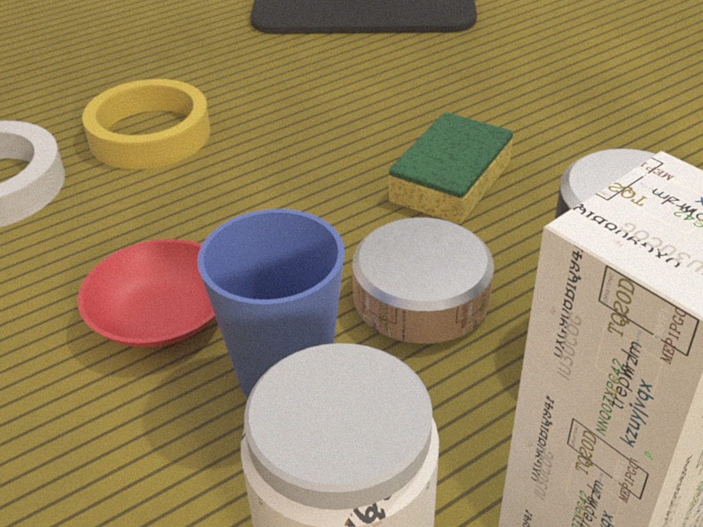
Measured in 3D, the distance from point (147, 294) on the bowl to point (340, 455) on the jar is 26.2 cm.
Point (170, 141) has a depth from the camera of 64.9 cm.
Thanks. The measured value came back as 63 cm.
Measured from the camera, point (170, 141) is 63 cm away.
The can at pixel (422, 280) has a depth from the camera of 48.7 cm.
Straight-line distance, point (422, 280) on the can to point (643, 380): 22.2 cm.
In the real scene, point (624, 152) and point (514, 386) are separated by 13.8 cm, point to point.
